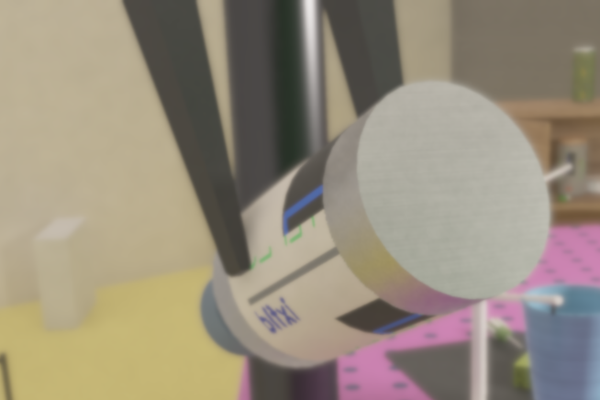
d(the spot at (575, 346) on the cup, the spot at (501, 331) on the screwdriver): 45.1 cm
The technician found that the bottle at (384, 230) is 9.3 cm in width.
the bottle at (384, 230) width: 9.3 cm
